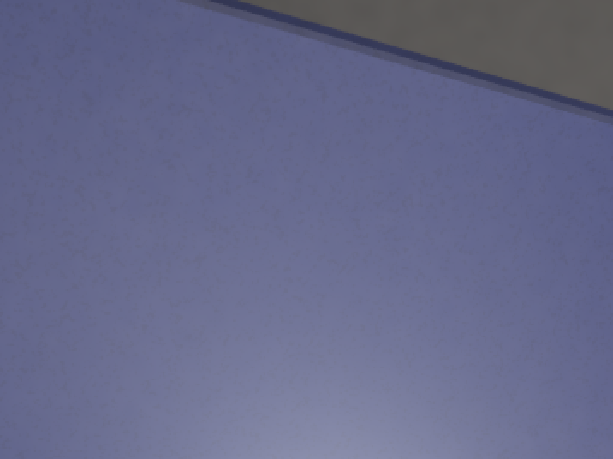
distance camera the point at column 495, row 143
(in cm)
27.2
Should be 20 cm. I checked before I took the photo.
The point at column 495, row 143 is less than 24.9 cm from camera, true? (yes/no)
Yes
